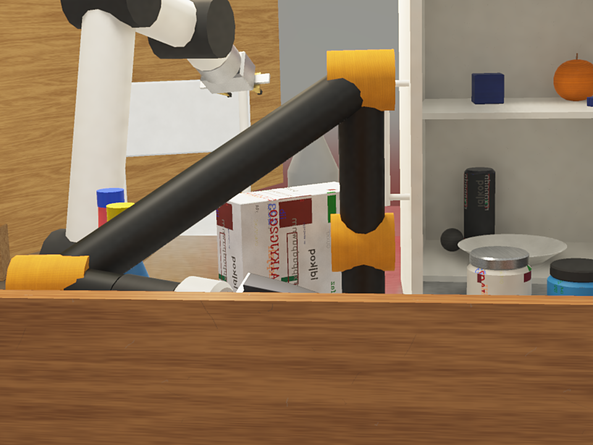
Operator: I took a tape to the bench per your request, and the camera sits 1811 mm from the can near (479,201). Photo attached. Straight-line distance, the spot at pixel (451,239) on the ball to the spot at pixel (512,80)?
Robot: 296 mm
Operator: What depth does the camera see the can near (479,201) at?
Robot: 1811 mm
